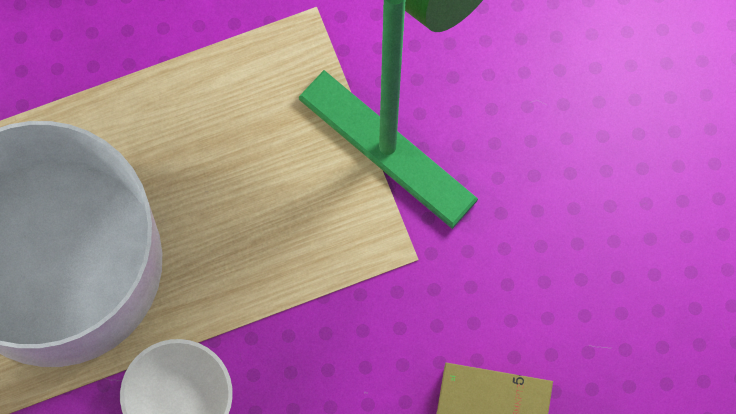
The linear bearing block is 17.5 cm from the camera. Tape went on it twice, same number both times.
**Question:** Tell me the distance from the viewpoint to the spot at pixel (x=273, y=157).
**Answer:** 143 cm

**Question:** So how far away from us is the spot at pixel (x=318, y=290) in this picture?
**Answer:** 140.3 cm

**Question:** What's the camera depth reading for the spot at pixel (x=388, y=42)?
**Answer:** 117 cm

